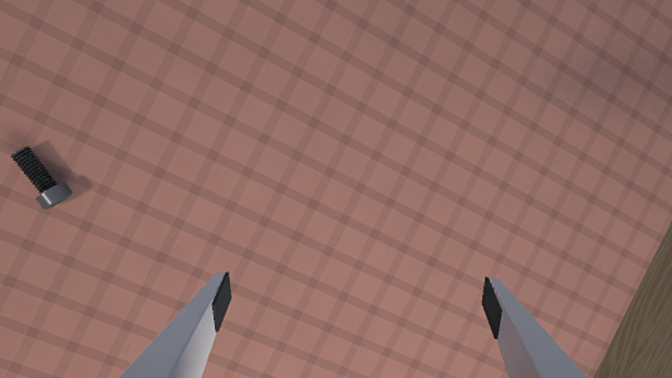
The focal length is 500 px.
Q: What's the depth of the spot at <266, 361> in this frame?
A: 18.2 inches
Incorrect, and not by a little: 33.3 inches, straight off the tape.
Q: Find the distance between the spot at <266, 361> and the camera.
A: 33.3 inches
